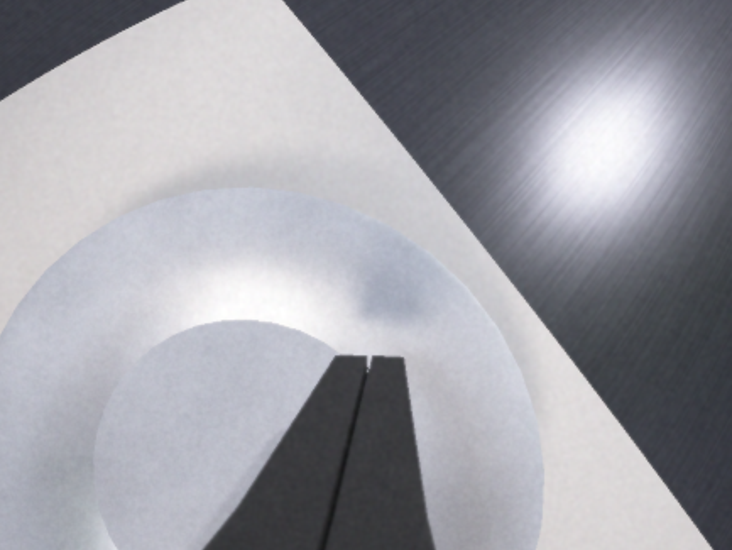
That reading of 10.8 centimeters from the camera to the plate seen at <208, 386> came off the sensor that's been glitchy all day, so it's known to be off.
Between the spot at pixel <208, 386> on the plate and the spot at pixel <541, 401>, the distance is 8.7 centimeters.
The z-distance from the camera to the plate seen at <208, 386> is 13.8 centimeters.
